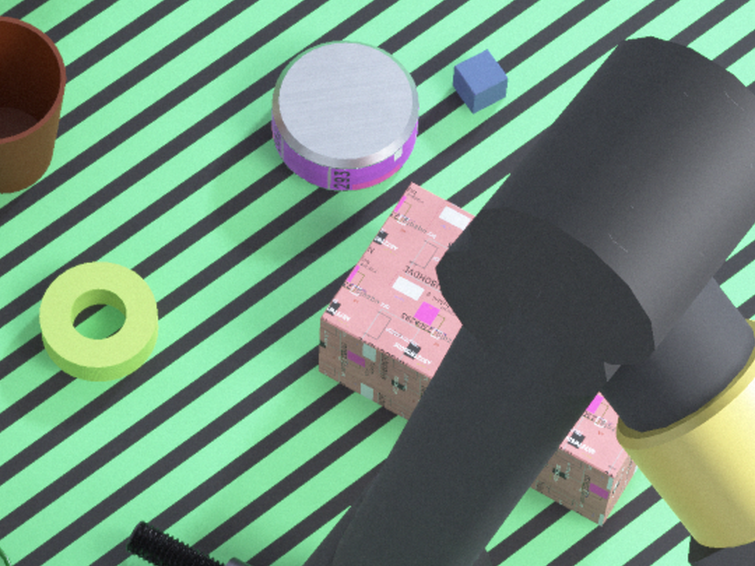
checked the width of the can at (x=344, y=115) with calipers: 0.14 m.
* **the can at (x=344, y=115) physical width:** 0.14 m
